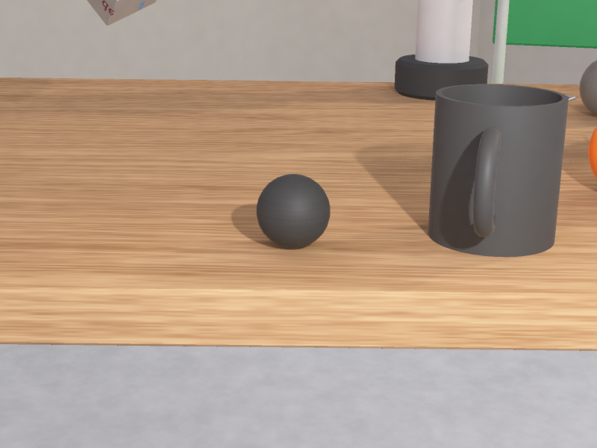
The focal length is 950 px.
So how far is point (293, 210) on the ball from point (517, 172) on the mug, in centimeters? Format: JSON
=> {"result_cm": 11.7}
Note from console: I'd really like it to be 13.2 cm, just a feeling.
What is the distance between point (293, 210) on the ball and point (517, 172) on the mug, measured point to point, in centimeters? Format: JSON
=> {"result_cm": 11.7}
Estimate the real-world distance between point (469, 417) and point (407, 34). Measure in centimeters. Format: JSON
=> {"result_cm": 324.4}
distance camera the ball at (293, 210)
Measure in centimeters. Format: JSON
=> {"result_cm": 49.2}
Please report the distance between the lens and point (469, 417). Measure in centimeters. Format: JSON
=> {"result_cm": 176}
